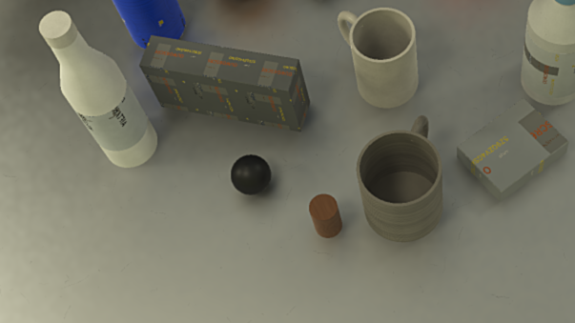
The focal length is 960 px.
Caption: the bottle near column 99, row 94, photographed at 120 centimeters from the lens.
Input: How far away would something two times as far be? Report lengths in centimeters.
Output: That comes to 240 centimetres.
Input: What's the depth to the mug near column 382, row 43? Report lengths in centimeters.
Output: The camera is 134.3 centimetres from the mug near column 382, row 43.
